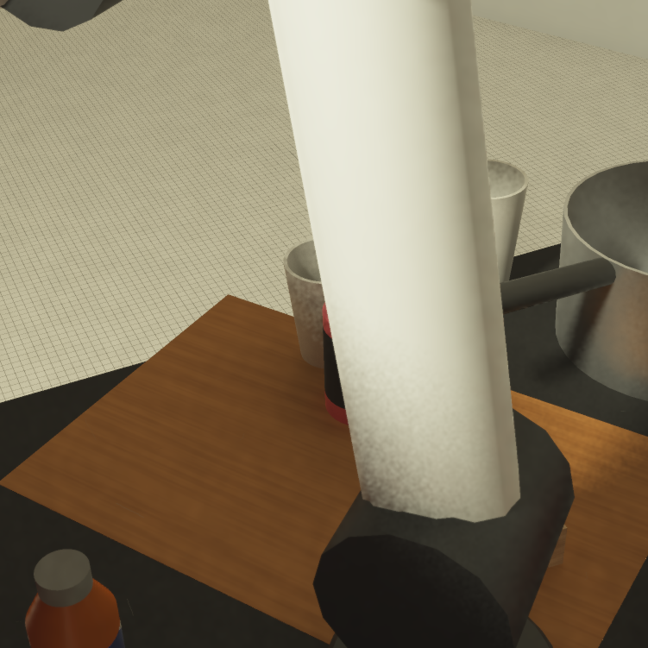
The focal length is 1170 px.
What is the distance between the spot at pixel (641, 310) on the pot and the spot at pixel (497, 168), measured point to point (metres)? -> 0.211 meters
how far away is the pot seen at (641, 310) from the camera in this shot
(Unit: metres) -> 0.881 meters
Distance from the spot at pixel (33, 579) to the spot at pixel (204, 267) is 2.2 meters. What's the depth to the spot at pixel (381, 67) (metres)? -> 0.459 meters
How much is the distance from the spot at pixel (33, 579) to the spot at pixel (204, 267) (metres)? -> 2.2 meters
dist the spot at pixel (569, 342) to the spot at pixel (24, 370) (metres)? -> 1.875 meters
